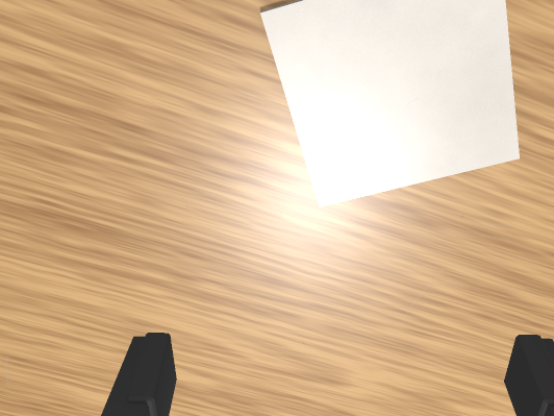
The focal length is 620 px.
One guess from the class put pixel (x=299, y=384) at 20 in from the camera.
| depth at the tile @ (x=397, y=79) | 11.6 in. |
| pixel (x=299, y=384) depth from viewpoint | 16.1 in. |
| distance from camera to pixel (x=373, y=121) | 12 in. |
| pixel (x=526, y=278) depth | 14.2 in. |
